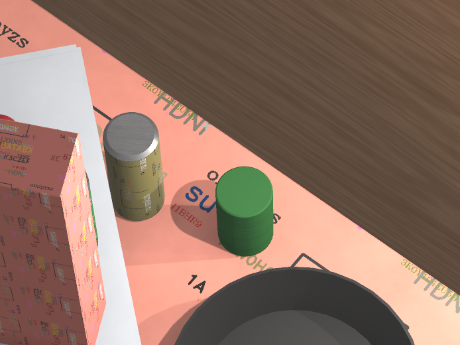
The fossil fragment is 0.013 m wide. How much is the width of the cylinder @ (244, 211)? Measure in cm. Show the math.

Distance from the camera ≈ 238.4 cm
Opposite edges: (217, 212), (272, 211)
Apparent size = √((272 - 217)² + (212 - 211)²) = 55 px
Focal length ≈ 2500 px
Physical size = distance from the camera · apparent size / focal length = 238.4 · 55 / 2500 = 5.2 cm
